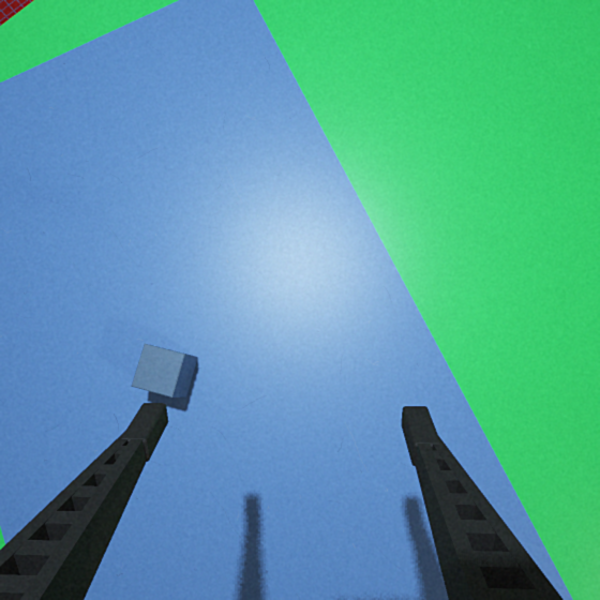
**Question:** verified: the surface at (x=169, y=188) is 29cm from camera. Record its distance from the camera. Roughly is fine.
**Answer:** 29cm.

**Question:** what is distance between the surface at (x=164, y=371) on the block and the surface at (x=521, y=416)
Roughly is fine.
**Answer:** Straight line: 20cm.

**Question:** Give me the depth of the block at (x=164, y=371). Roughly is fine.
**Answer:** It's 24cm away.

